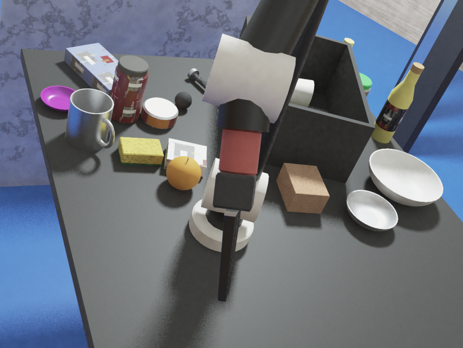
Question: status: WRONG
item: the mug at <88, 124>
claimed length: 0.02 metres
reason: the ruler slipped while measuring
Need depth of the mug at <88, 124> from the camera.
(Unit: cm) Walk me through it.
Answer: Actual size ≈ 13.4 cm
Edge pixels: (89, 88), (89, 151)
Apparent size = 151 − 88 = 63 px
Focal length ≈ 610 px
Depth = focal length × actual size / apparent size = 610 × 13.4 / 63 = 129.7 cm
